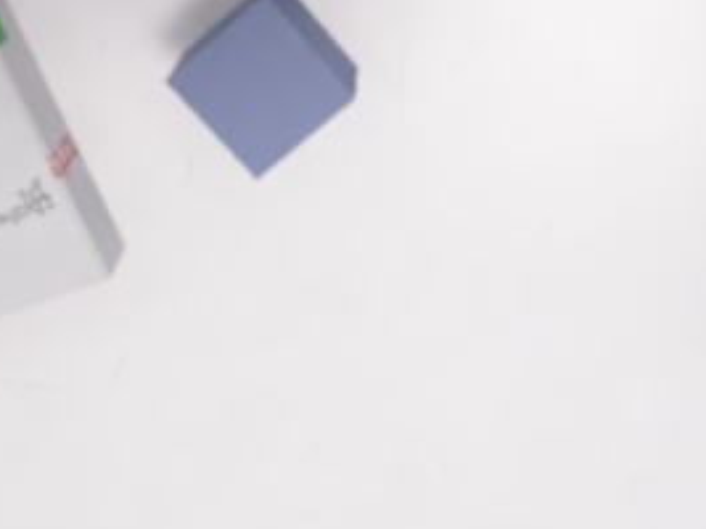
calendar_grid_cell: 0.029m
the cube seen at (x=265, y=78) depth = 0.32m
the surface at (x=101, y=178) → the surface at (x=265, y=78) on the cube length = 0.072m
